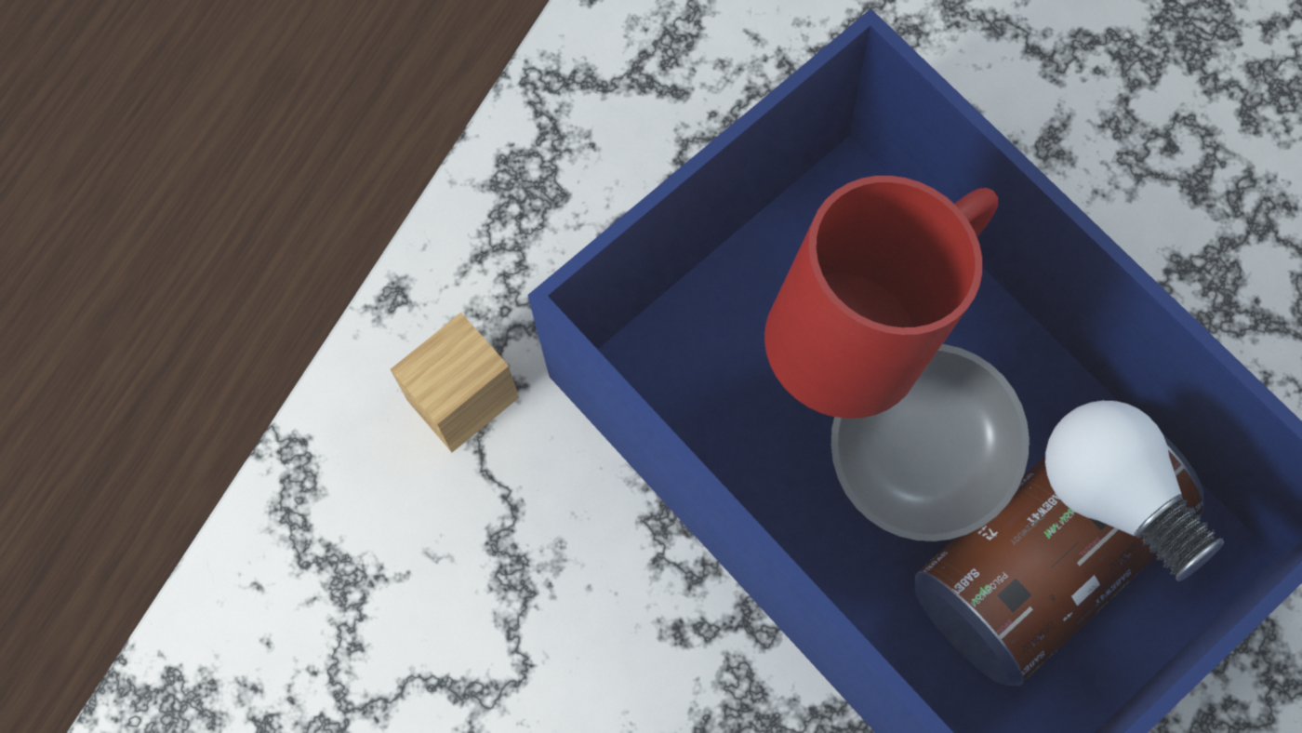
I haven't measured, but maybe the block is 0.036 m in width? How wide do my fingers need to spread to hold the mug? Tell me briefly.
Around 0.068 m, I'd say.
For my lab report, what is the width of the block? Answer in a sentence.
I'd estimate 0.045 m.
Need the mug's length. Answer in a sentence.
It measures roughly 0.109 m.
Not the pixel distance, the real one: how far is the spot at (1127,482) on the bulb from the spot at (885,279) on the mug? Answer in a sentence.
The distance is about 0.138 m.
